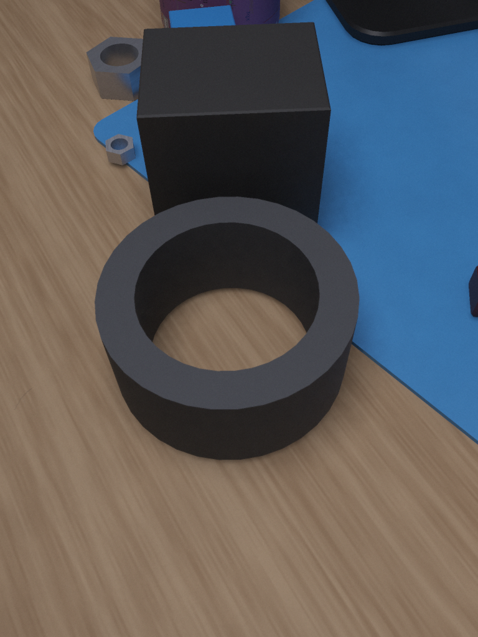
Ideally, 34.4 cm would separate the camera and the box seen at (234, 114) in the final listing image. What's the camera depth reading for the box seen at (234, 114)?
approx. 26.3 cm
